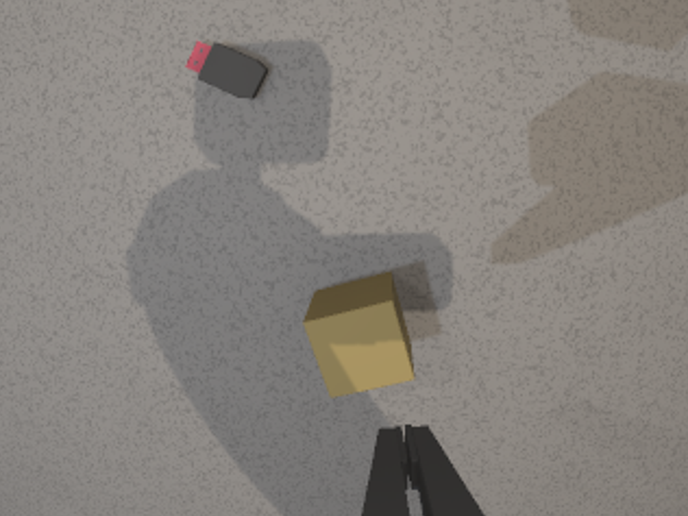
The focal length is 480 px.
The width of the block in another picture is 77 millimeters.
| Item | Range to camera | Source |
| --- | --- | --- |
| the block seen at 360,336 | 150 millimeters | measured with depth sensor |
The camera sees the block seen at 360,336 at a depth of 150 millimeters.
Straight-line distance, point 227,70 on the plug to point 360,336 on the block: 98 millimeters.
